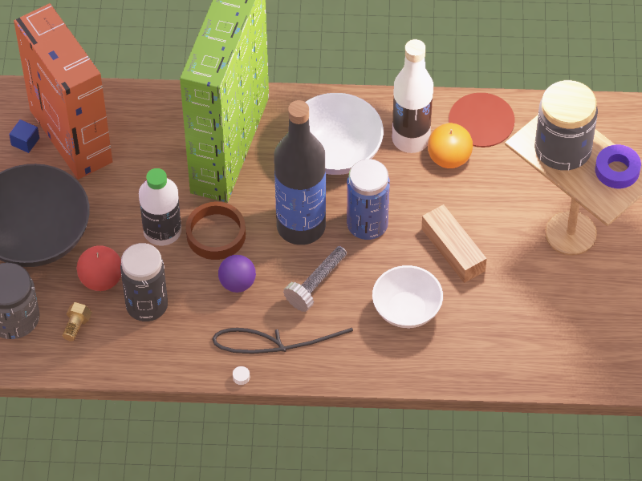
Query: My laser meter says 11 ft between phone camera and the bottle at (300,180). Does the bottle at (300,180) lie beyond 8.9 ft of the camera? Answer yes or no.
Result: Yes
